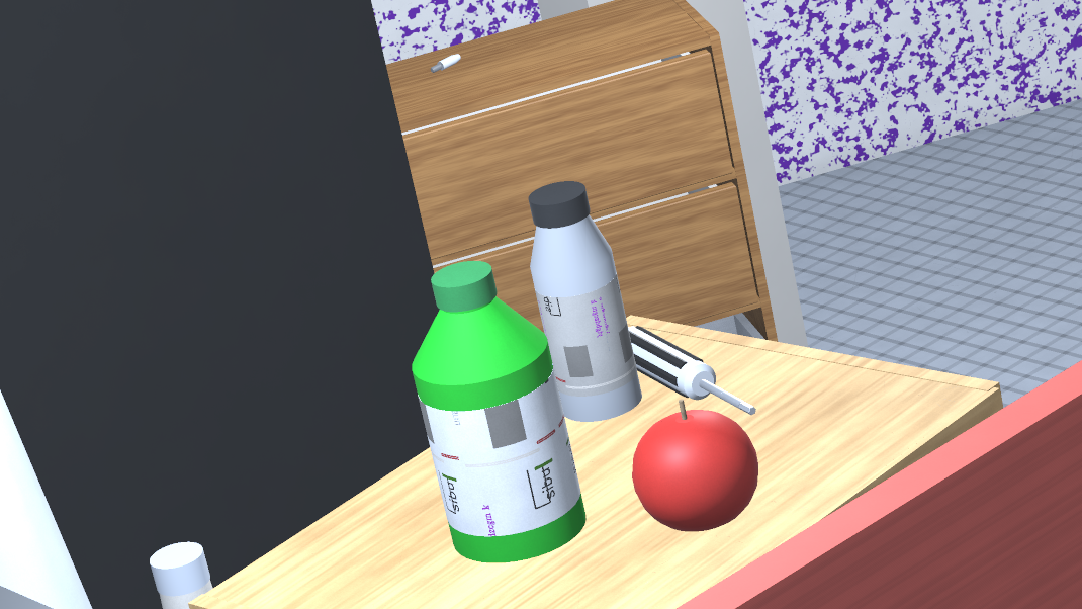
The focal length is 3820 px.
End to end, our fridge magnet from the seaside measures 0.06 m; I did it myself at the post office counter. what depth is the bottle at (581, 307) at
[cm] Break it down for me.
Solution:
Physical size ≈ 12.7 cm
Endpoints: (554, 183), (605, 419)
Size in pixels = √((605 − 554)² + (419 − 183)²) = 241 px
Distance from the camera = focal length × physical size ÷ size in pixels = 3820 × 12.7 ÷ 241 = 201.3 cm
